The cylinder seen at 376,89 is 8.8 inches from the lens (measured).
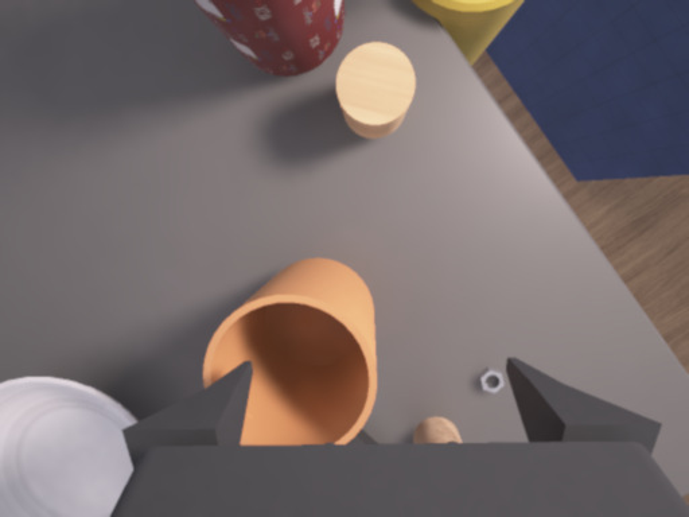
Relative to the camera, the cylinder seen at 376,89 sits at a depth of 8.8 inches.
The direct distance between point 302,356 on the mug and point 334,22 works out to 7.7 inches.
